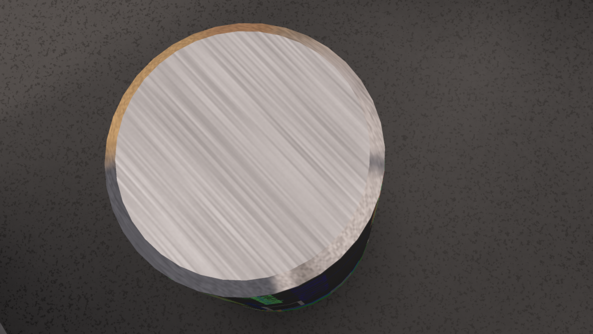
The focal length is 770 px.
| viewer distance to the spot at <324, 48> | 0.21 m |
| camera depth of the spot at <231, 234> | 0.19 m |
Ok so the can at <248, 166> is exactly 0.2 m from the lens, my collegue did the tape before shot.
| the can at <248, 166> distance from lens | 0.2 m |
